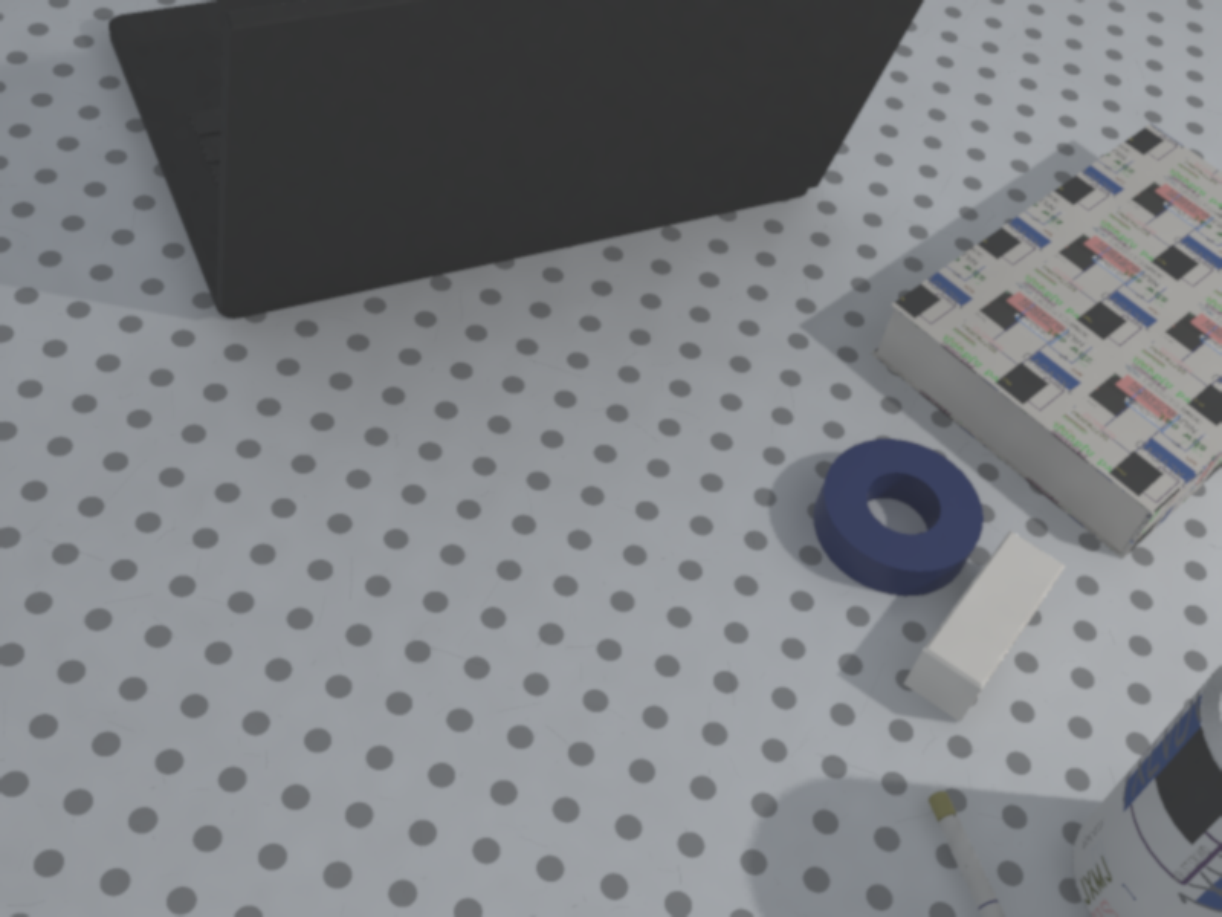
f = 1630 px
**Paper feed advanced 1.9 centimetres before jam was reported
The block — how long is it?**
around 7.9 centimetres

